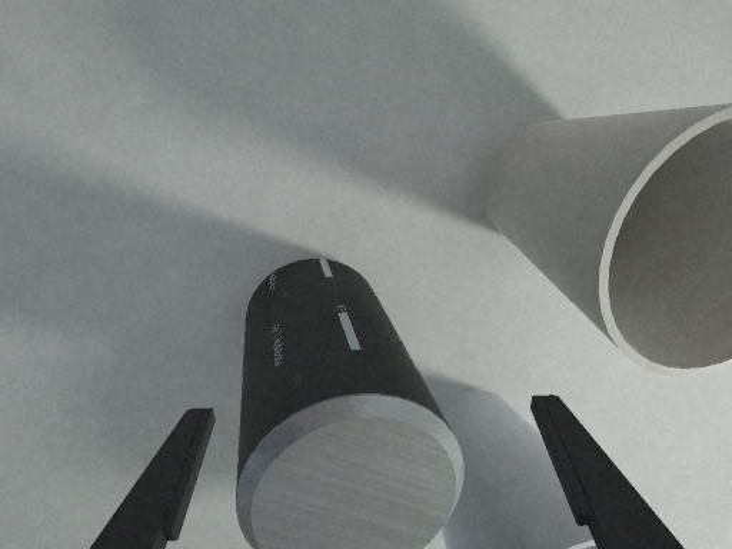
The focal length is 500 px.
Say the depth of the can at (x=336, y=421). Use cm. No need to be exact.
13
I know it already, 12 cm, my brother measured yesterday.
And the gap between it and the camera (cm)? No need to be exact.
12
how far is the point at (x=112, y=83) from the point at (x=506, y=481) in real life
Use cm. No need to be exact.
21
